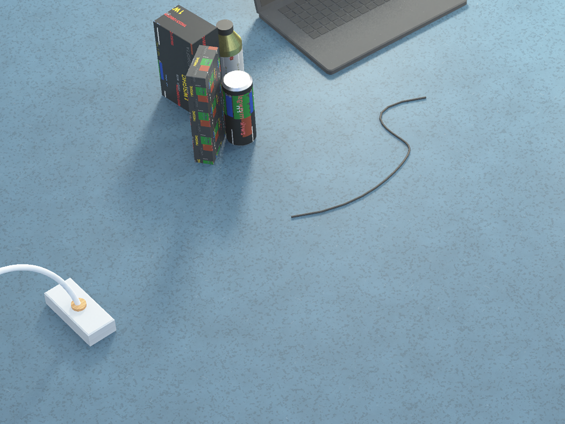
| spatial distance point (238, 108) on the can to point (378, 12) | 43cm |
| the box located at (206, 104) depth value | 311cm |
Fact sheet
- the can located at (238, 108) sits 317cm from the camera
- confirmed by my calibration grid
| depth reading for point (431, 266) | 301cm |
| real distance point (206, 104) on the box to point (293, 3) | 46cm |
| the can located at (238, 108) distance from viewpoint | 317cm |
